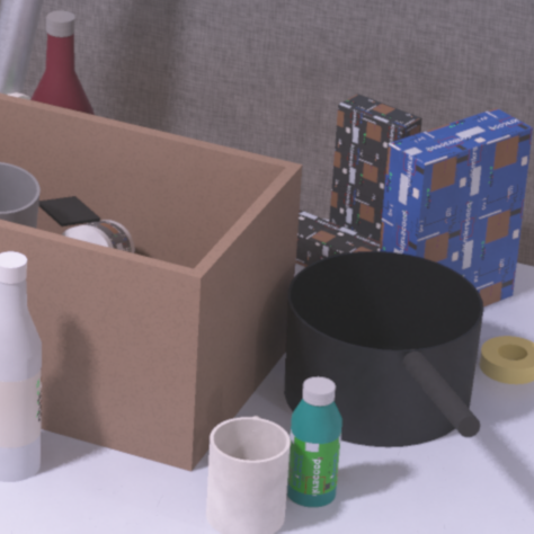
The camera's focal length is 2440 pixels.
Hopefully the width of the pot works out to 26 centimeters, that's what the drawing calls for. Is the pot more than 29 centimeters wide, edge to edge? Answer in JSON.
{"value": false}
